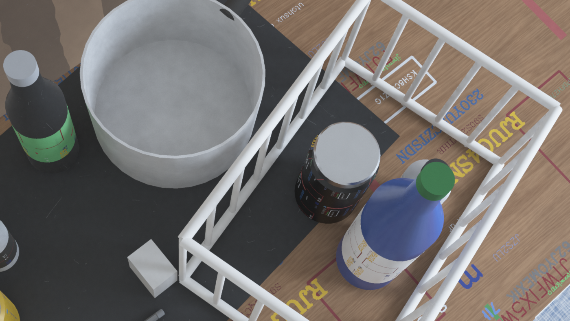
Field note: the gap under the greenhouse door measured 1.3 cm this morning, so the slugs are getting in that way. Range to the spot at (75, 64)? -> approx. 166.2 cm
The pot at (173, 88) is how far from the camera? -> approx. 108.2 cm
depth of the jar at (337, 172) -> approx. 91.7 cm
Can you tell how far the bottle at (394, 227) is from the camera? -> approx. 83.7 cm
